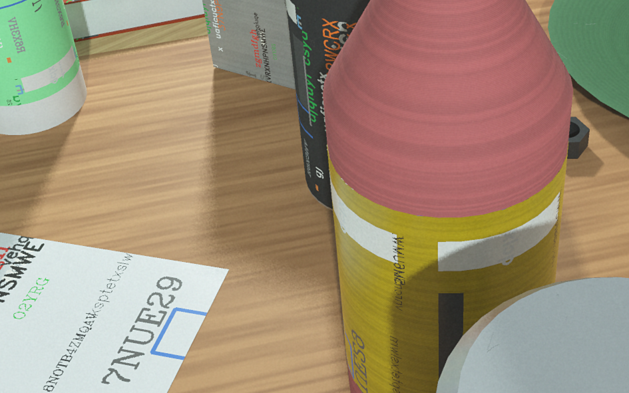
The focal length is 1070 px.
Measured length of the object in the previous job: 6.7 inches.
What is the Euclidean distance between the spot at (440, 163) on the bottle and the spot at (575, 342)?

2.6 inches

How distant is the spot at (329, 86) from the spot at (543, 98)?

2 inches

